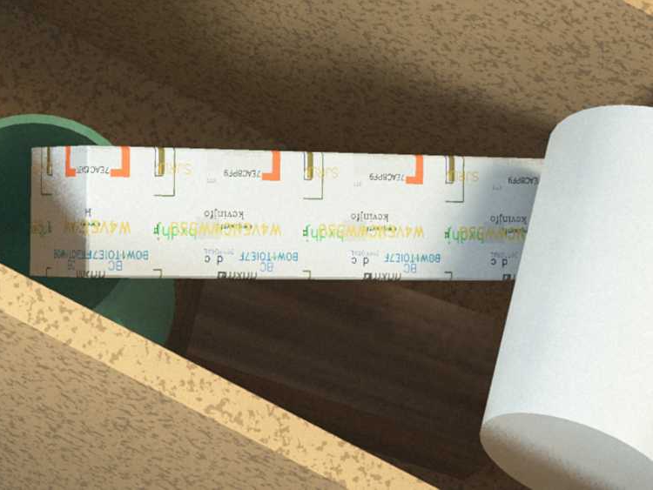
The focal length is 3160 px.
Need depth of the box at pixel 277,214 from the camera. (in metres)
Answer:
around 1.002 metres
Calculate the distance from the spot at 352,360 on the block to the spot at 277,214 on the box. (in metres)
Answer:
around 0.144 metres
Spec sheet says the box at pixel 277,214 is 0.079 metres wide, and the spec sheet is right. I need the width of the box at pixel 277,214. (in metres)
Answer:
0.079 metres
